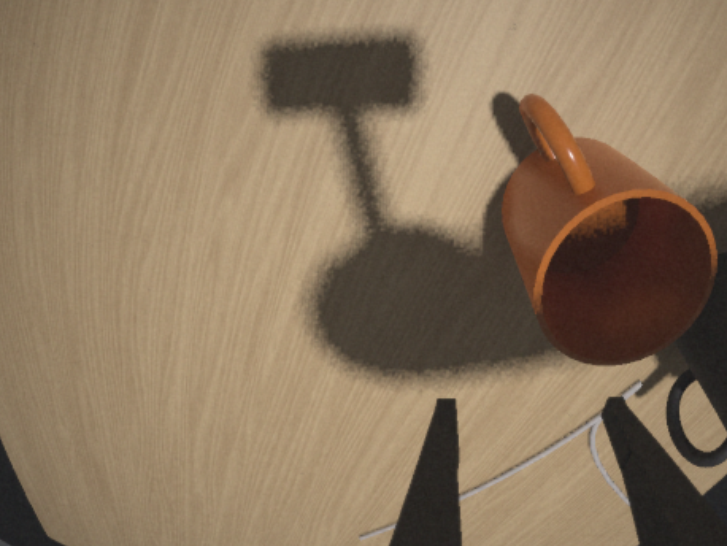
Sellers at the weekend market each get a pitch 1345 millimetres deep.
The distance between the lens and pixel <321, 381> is 312 millimetres.
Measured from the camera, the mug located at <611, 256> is 237 millimetres away.
